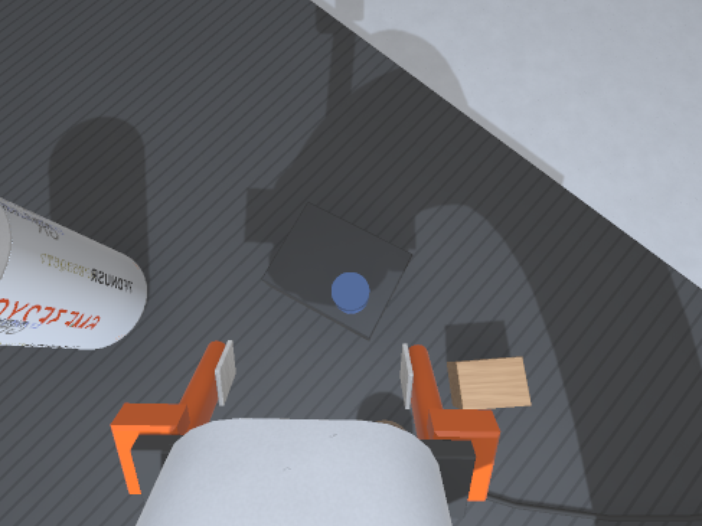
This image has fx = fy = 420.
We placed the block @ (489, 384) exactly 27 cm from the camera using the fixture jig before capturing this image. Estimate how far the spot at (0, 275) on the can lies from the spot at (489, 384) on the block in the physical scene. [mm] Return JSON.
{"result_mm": 269}
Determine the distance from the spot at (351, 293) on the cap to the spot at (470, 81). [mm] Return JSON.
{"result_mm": 1338}
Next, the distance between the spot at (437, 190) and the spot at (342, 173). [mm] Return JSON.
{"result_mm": 79}
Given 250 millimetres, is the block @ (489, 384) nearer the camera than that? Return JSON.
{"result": false}
